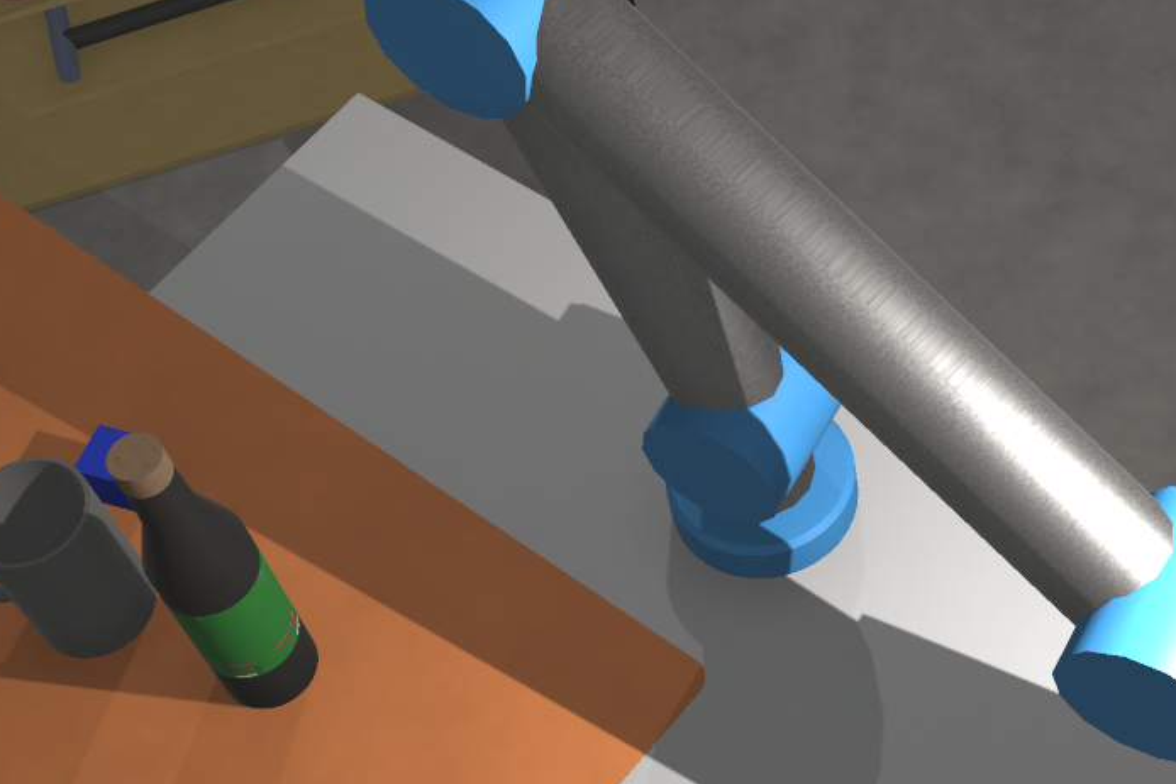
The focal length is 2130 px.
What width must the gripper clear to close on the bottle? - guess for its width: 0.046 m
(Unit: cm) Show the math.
Distance ~ 116.8 cm
Edges: (161, 599), (251, 539)
Size in pixels = sqrt((251 - 161)**2 + (599 - 539)**2) = 108 px
True size = distance * size in pixels / focal length = 116.8 * 108 / 2130 = 5.9 cm
